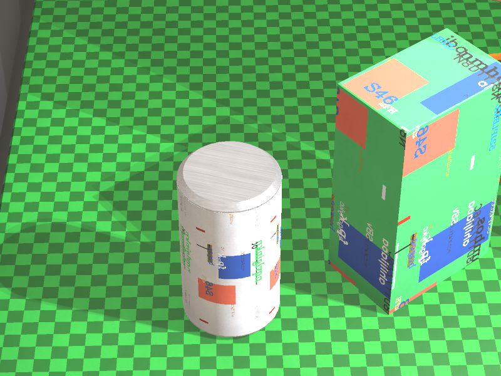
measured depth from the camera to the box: 84.5 cm
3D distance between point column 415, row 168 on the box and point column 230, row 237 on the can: 12.3 cm
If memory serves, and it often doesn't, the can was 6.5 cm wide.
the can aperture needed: 6.4 cm
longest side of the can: 13.3 cm
